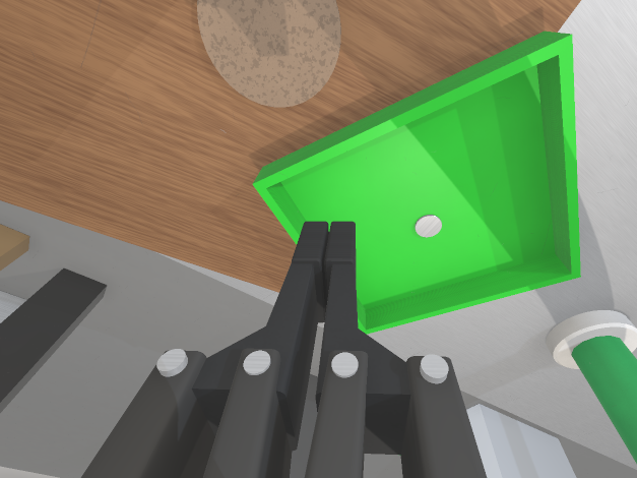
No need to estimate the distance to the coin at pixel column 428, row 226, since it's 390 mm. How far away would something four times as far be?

That comes to 1560 mm.

